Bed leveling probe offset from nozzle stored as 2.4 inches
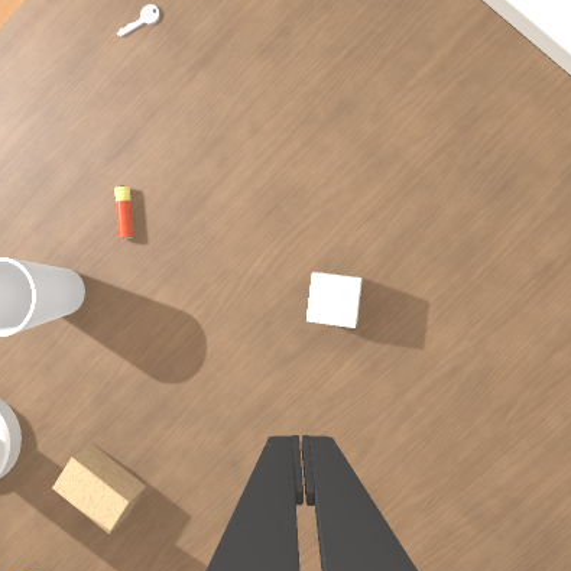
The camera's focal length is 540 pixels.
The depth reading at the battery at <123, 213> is 20.5 inches.
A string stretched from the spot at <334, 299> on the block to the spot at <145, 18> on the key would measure 13.3 inches.
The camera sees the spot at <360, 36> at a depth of 19.3 inches.
